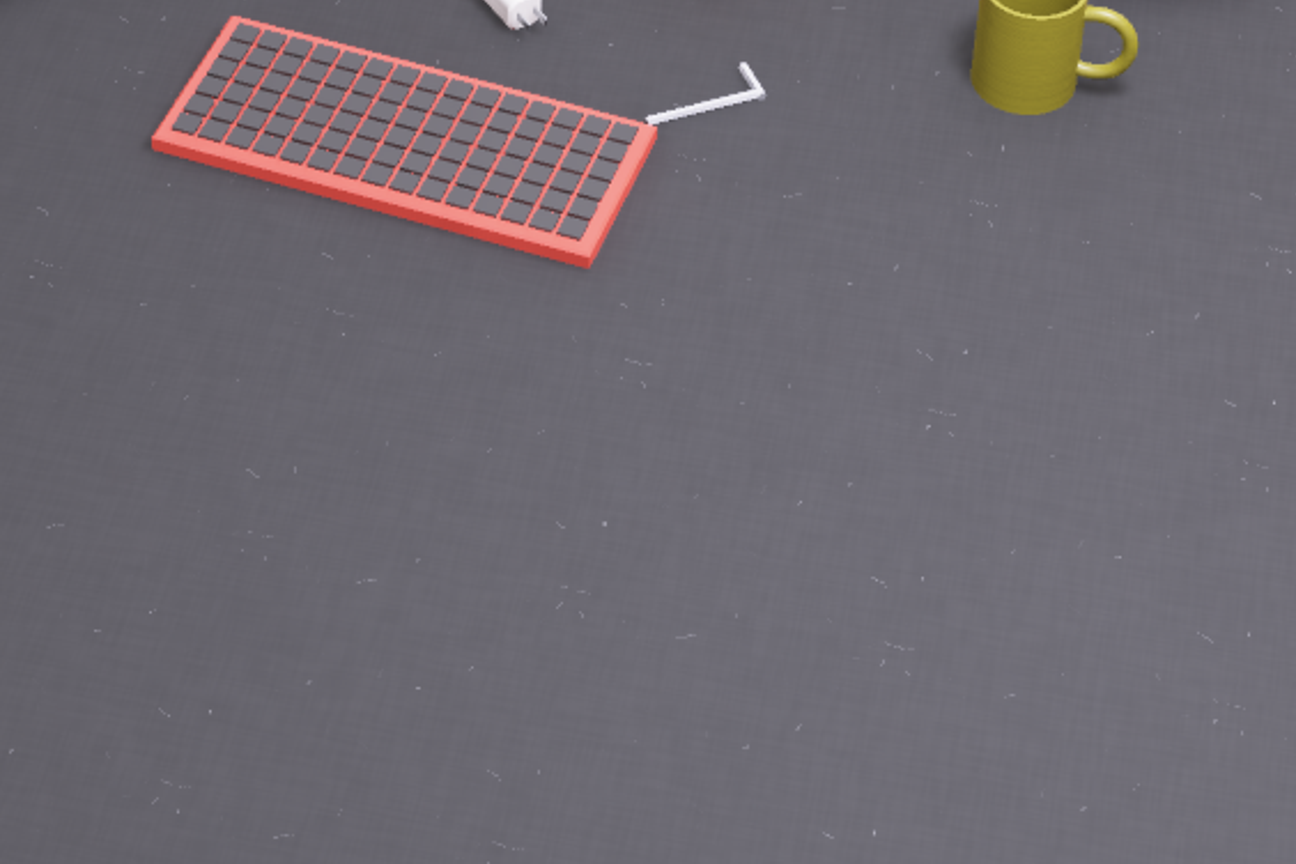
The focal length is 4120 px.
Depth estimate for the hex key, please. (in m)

2.7 m

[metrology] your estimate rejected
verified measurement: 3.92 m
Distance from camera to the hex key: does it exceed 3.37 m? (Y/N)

Y

